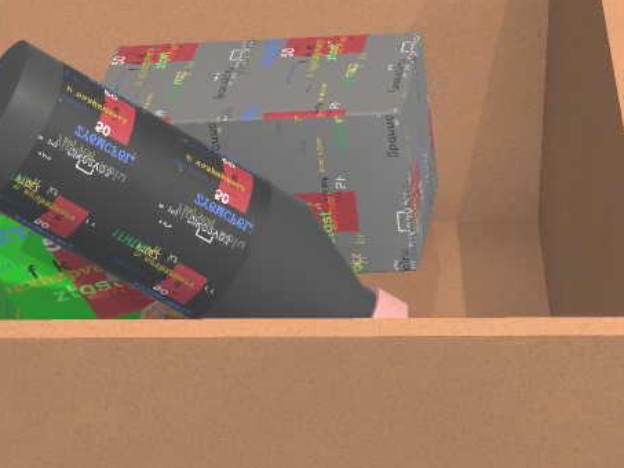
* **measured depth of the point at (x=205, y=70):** 146.8 centimetres.
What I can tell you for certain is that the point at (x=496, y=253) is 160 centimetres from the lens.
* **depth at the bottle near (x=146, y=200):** 134.8 centimetres.
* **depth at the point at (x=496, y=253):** 160 centimetres.
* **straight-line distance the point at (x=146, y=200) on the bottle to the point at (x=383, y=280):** 25.3 centimetres.
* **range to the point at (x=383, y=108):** 140.9 centimetres.
